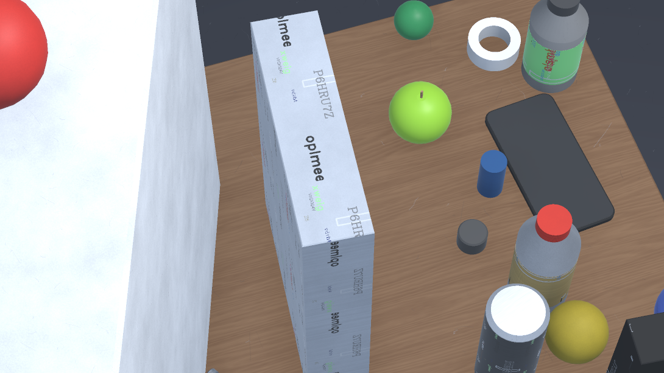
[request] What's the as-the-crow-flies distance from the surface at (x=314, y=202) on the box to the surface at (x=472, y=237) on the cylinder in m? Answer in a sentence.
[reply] It comes to 0.333 m.
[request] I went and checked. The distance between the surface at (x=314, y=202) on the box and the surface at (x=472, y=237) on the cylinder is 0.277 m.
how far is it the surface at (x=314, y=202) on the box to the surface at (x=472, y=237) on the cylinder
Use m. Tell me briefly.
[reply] Straight line: 0.277 m.
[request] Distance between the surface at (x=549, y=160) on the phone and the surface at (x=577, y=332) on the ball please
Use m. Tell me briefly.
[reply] 0.17 m
